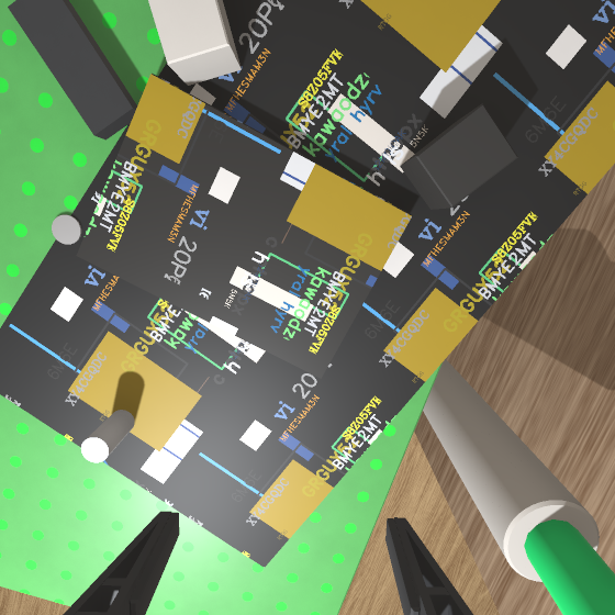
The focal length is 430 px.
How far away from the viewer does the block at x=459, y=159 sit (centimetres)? The block at x=459, y=159 has a depth from the camera of 30.5 centimetres.
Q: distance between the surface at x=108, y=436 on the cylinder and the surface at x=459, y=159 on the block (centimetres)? In the real scene, the surface at x=108, y=436 on the cylinder and the surface at x=459, y=159 on the block are separated by 35.4 centimetres, point to point.
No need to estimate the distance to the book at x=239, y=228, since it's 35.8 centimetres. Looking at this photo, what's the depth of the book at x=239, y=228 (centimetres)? The z-distance from the camera to the book at x=239, y=228 is 35.8 centimetres.
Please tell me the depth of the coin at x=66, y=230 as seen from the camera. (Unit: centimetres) In camera coordinates, the coin at x=66, y=230 has a depth of 37.7 centimetres.
